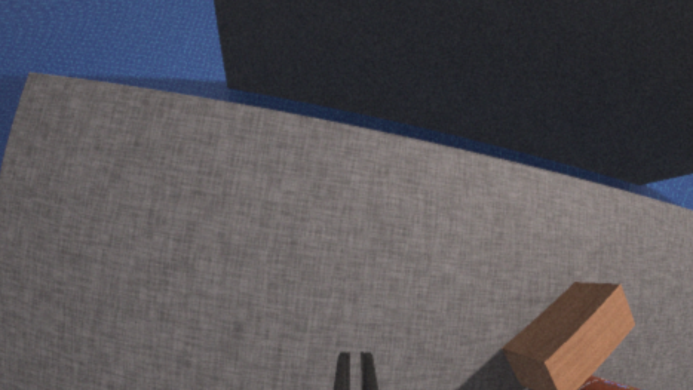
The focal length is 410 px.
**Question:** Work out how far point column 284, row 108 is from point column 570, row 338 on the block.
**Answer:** 1.013 meters

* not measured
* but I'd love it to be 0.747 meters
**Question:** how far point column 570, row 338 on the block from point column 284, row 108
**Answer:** 1.013 meters

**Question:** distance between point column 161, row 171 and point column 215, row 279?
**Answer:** 0.064 meters

